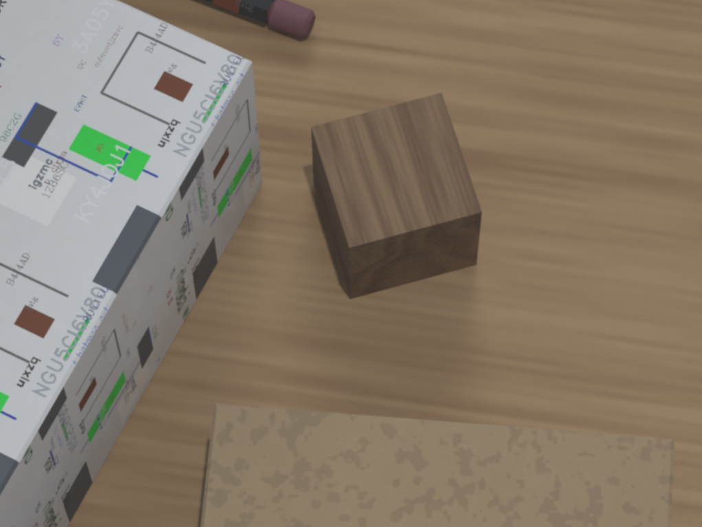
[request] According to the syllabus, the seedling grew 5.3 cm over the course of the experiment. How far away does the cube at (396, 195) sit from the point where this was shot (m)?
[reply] 0.646 m
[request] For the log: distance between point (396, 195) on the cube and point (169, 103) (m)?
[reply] 0.064 m
